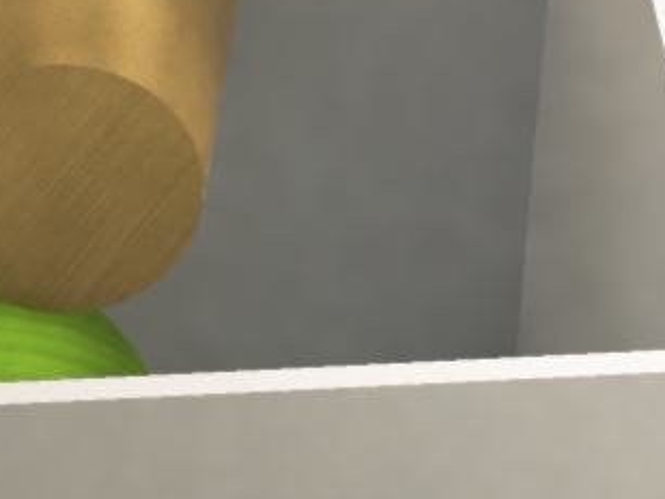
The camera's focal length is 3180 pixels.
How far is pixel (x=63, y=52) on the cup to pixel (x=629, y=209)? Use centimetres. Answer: roughly 12 cm
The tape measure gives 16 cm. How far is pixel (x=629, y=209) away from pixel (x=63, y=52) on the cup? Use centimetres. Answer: 16 cm
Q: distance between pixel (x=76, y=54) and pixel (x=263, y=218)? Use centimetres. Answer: roughly 24 cm
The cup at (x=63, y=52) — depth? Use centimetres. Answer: roughly 81 cm
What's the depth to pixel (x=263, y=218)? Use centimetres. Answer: roughly 104 cm
